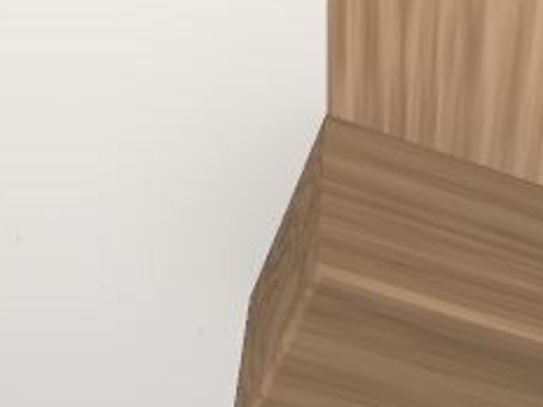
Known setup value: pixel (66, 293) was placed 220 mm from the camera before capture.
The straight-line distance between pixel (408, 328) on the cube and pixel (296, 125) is 54 mm.
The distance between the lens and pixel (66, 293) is 220 mm.
